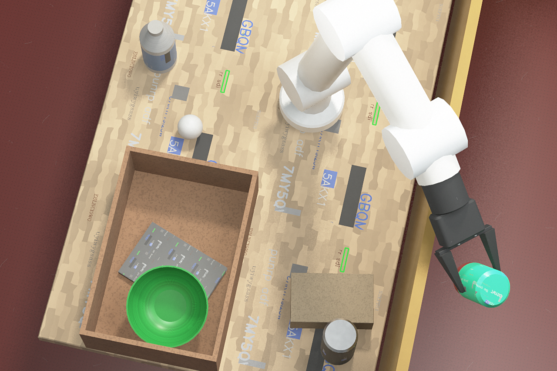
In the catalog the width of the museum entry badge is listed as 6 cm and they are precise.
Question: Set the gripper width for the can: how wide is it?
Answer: Approximately 6 cm.

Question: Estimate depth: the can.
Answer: Approximately 284 cm.

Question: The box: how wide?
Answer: Approximately 9 cm.

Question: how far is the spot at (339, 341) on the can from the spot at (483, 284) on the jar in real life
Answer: Approximately 35 cm.

